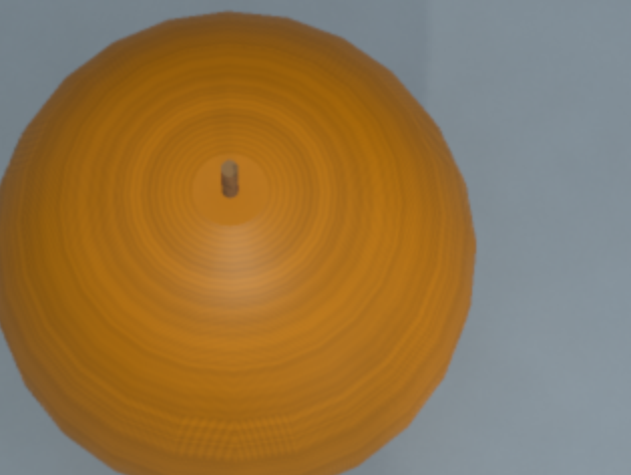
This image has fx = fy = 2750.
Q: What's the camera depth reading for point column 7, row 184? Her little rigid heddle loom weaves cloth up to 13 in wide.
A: Around 16.7 in.
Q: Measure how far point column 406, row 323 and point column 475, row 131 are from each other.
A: ~3.1 in
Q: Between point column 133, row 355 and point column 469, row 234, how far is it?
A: About 2.3 in.
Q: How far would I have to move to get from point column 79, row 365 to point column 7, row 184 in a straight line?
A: I'd say 1.3 in.
